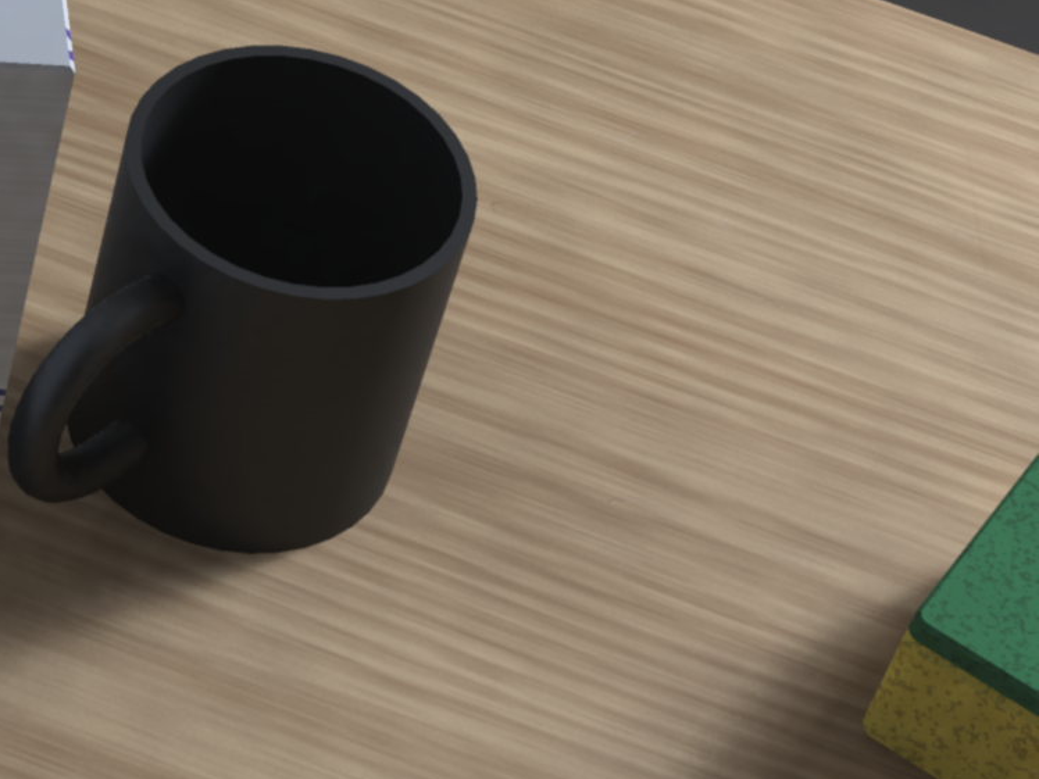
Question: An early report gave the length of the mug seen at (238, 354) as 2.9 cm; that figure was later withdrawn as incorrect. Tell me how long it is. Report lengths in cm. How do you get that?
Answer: Depth ~ 80.5 cm
Endpoints: (172, 536), (330, 54)
Span in the image = sqrt((330 - 172)**2 + (536 - 54)**2) = 507 px
Focal length ~ 3990 px
Physical span = depth * span in the image / focal length = 80.5 * 507 / 3990 = 10.2 cm
